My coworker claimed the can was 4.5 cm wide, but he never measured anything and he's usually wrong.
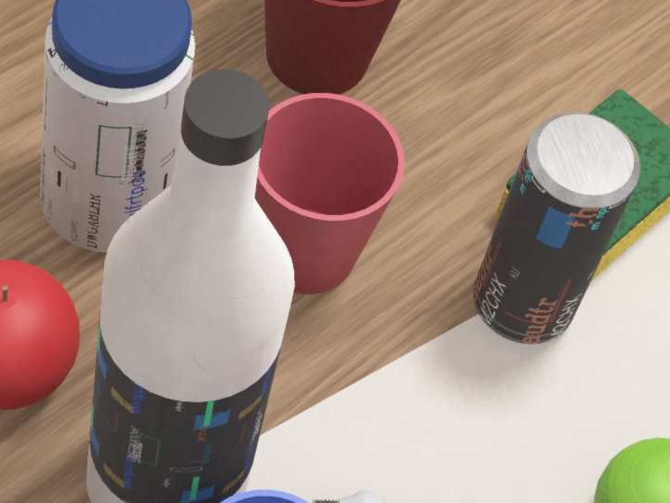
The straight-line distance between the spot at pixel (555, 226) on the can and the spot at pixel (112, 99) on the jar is 21.1 cm.
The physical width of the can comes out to 5.2 cm.
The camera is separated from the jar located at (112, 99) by 89.8 cm.
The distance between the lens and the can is 91.6 cm.
